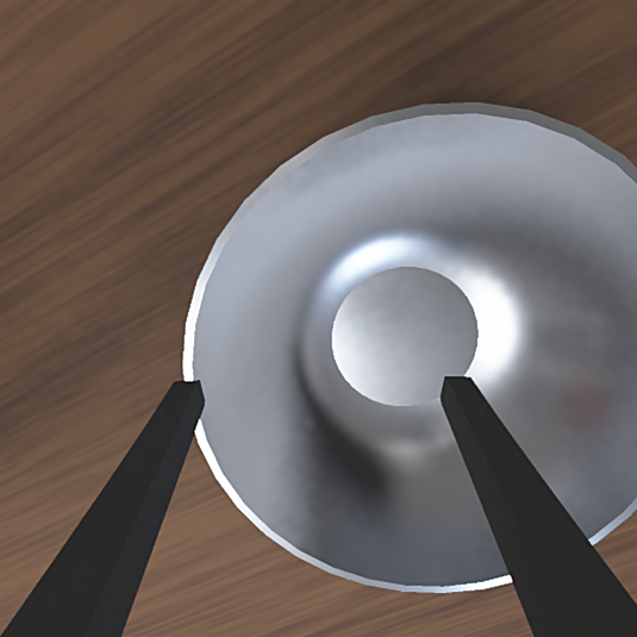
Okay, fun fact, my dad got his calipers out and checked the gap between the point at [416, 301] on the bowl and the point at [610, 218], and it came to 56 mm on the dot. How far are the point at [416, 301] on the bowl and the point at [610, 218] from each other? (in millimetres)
56 mm
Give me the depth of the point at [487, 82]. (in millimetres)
110 mm
